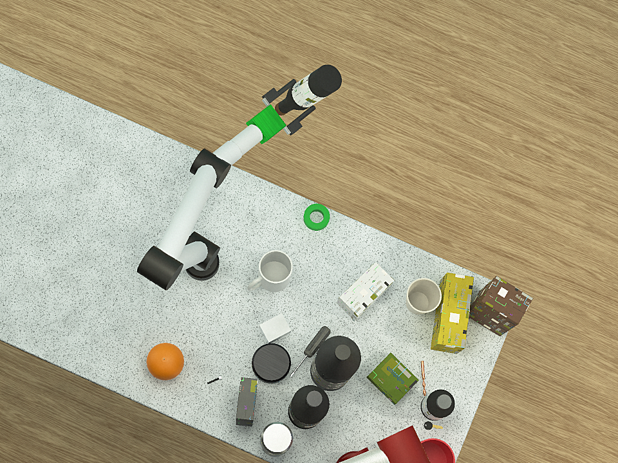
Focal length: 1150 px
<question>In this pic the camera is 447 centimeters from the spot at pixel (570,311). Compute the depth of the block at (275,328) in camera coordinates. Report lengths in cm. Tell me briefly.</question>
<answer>338 centimeters from the camera.</answer>
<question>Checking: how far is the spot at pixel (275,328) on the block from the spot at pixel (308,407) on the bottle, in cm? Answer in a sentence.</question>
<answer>It comes to 40 centimeters.</answer>
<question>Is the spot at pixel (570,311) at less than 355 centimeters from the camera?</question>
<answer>No.</answer>
